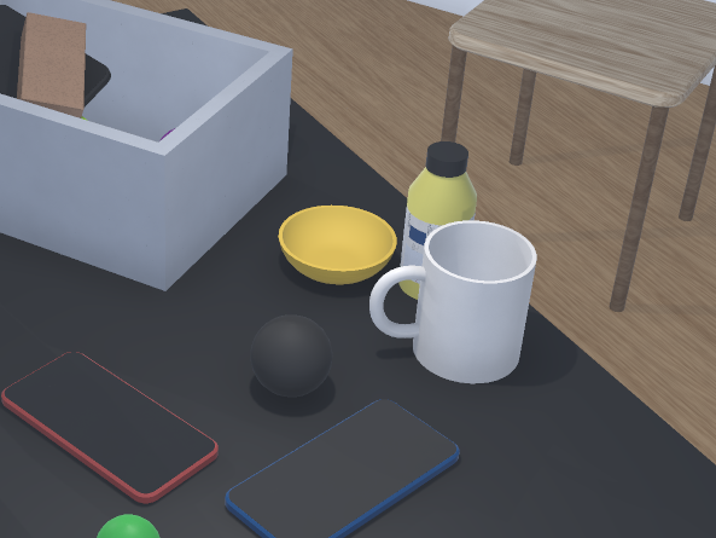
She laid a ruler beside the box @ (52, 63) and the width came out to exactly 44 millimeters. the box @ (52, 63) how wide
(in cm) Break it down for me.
Real size: about 4.4 cm (your figure)
No estimate is needed, so the answer is 4.4 cm.
